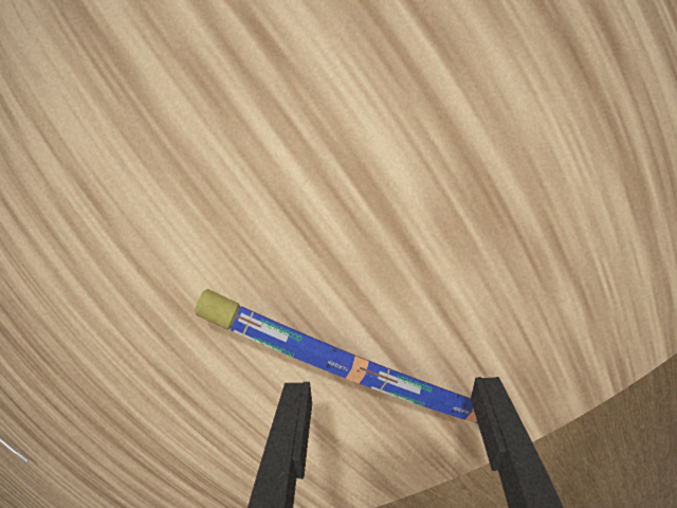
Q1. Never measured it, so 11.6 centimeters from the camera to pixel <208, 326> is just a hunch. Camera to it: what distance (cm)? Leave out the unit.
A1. 13.9

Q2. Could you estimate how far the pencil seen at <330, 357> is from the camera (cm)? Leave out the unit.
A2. 13.1

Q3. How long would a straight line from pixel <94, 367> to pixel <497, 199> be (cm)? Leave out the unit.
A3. 17.7

